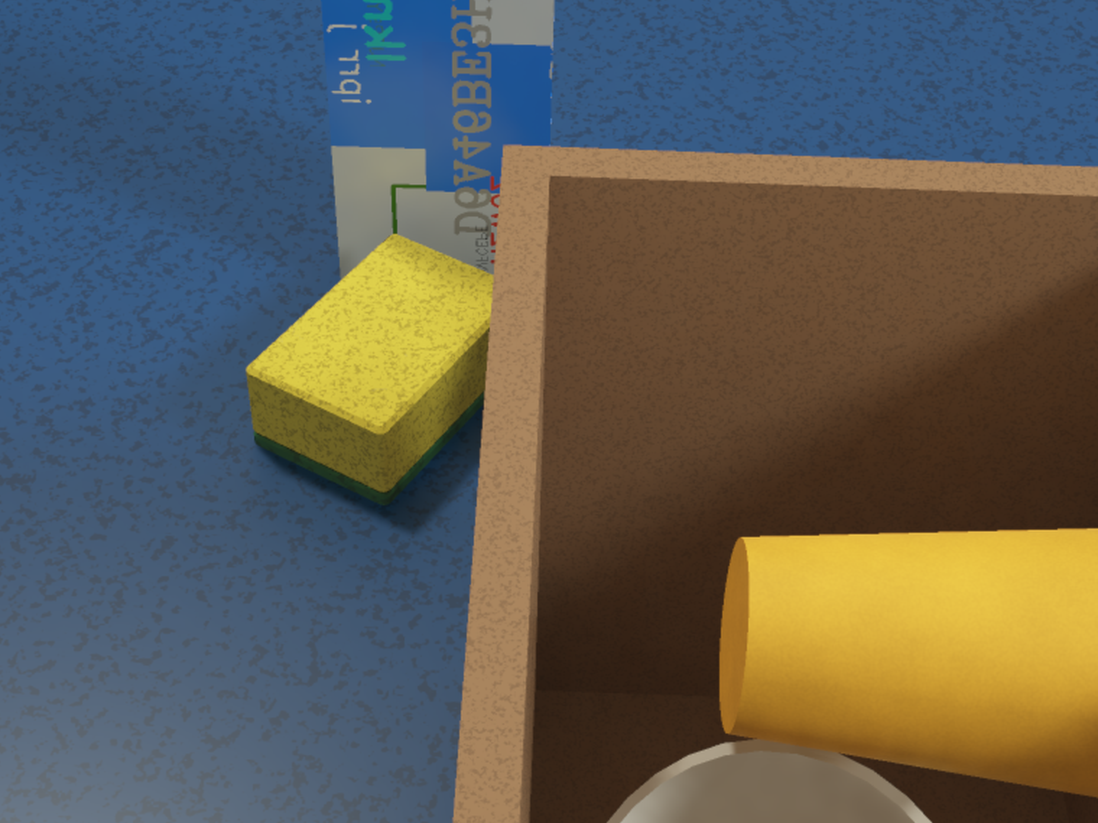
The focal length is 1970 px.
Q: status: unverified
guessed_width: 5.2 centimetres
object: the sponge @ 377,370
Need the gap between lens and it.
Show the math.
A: Actual size ≈ 7.1 cm
Edge pixels: (315, 304), (453, 433)
Apparent size = sqrt((453 - 315)^2 + (433 - 304)^2) = 189 px
Depth = focal length * actual size / apparent size = 1970 * 7.1 / 189 = 74.0 cm
